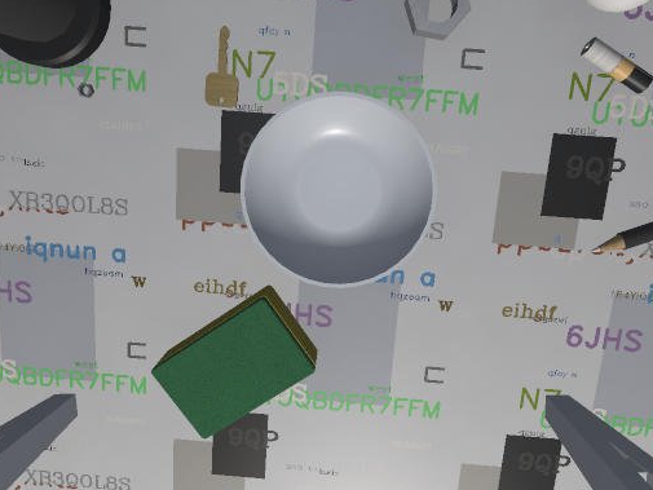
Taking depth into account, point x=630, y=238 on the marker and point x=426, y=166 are 0.16 m apart.
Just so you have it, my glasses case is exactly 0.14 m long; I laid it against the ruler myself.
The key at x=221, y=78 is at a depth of 0.39 m.
